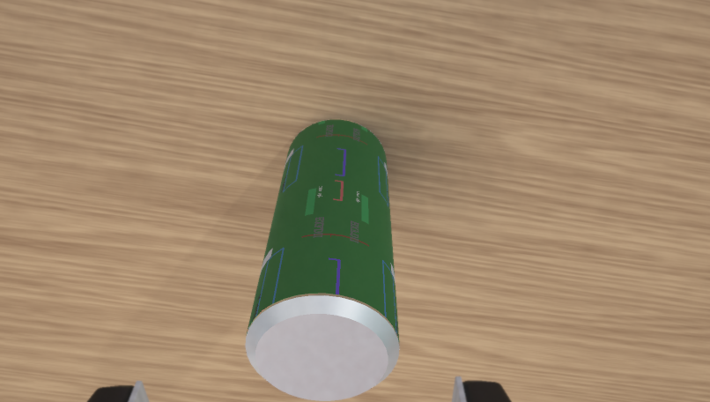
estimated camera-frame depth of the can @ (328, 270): 18 cm
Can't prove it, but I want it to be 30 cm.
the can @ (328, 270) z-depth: 18 cm
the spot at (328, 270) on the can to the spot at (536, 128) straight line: 16 cm
